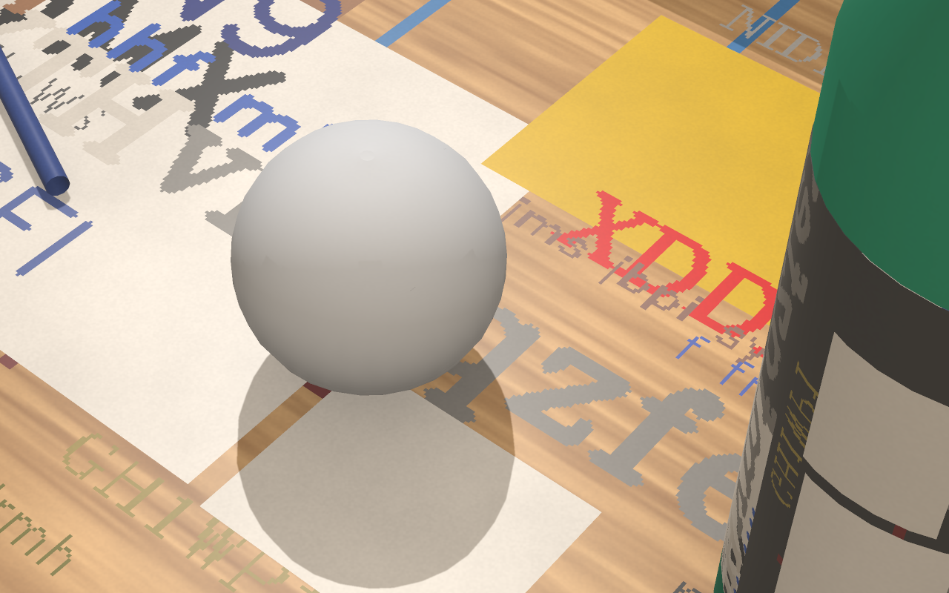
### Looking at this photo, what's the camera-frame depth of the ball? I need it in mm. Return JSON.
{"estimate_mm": 322}

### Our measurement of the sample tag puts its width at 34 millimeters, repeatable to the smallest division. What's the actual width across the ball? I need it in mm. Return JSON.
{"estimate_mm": 51}

